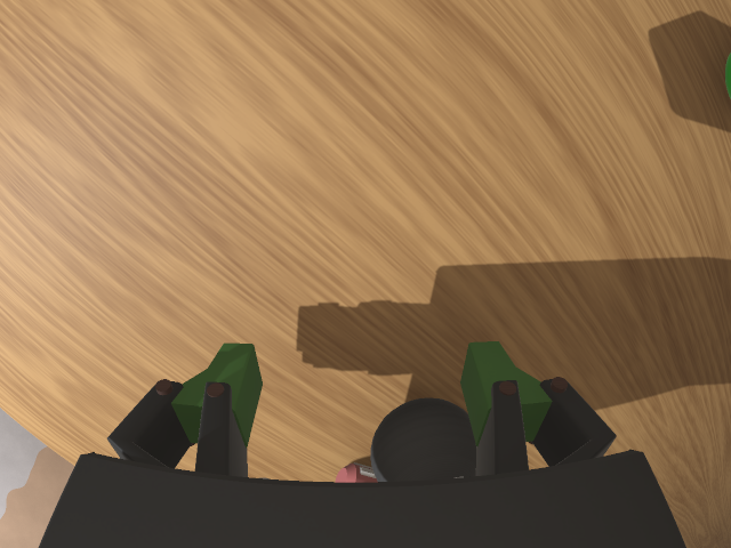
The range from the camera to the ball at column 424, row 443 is 4.8 in.
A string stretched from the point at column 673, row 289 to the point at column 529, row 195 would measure 3.9 in.
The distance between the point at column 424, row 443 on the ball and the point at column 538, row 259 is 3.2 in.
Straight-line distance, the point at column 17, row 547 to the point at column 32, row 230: 20.1 in.
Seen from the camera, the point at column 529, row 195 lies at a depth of 5.3 in.
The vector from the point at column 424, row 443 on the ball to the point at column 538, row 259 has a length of 3.2 in.
